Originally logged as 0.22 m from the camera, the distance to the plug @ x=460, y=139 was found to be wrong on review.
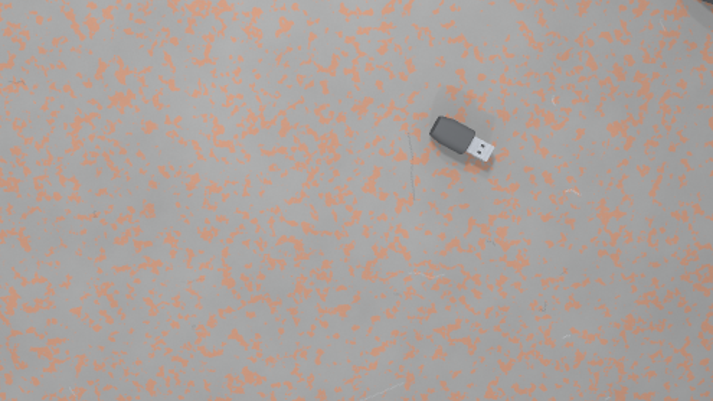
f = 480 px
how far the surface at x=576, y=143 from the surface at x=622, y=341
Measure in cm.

10.9

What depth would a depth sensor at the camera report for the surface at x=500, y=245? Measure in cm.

25.5

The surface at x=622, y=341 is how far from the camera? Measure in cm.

26.5

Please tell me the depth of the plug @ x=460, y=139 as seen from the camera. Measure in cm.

23.5

